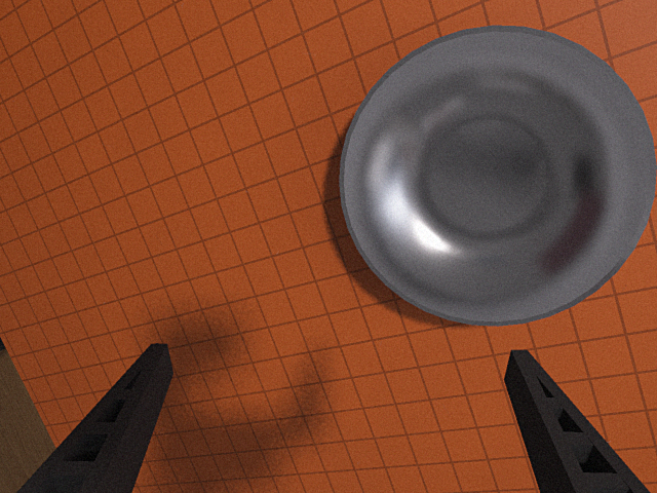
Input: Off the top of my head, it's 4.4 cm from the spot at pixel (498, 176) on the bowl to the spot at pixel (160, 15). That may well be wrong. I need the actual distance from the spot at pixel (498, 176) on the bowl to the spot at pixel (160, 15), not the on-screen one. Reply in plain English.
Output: Roughly 26.2 cm in a straight line.
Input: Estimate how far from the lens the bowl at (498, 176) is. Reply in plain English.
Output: It's about 32.3 cm away.
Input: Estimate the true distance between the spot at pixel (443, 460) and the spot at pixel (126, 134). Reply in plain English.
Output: 35.8 cm
